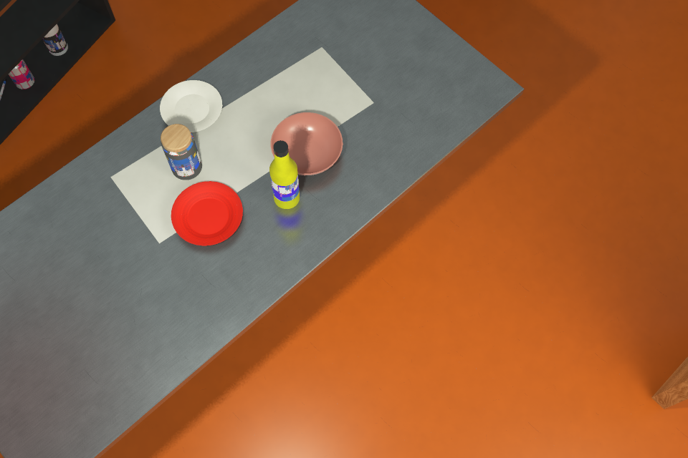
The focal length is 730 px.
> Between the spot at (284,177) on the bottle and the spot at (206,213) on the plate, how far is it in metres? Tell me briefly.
I'd say 0.23 metres.
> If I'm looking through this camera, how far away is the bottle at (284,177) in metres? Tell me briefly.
Depth: 1.55 metres.
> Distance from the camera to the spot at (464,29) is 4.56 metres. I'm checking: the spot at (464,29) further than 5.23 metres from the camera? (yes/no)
No.
